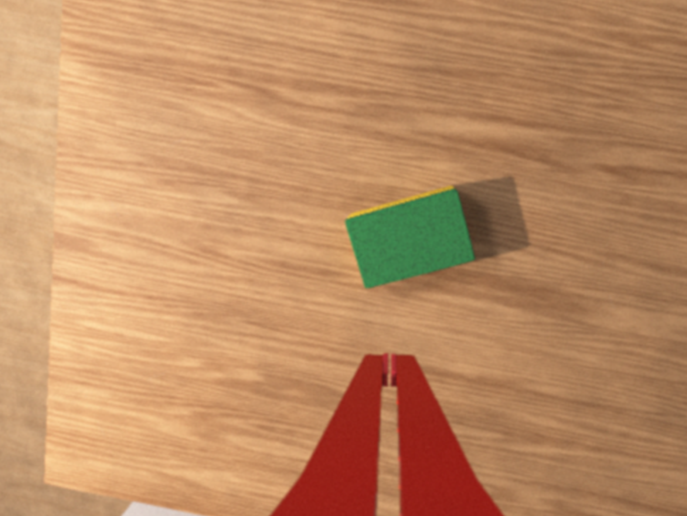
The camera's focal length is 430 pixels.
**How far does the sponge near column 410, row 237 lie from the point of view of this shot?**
Depth: 0.33 meters.

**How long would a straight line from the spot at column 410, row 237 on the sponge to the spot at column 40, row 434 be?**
Roughly 1.59 meters in a straight line.

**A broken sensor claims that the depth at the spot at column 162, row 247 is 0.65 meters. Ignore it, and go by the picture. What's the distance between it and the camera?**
It's about 0.4 meters away.

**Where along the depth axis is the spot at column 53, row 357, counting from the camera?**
Looks like 0.44 meters.

